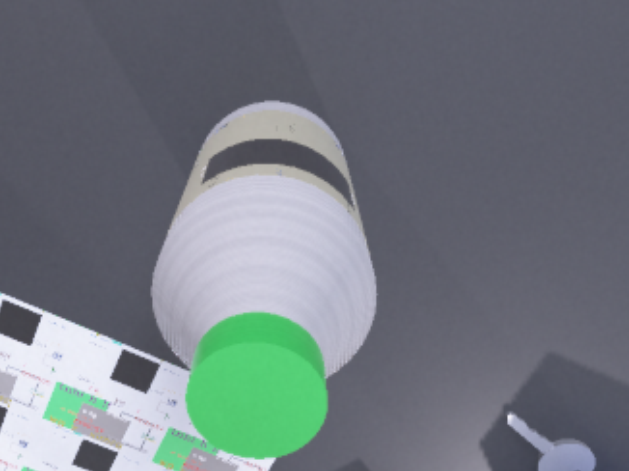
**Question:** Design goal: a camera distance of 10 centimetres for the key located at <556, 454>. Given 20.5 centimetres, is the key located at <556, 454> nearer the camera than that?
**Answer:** No

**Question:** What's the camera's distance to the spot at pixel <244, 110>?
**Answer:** Looks like 27.5 centimetres.

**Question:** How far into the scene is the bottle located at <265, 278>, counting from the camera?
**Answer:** About 16.5 centimetres from the camera.

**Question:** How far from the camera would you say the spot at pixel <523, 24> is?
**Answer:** Its depth is about 27.6 centimetres.

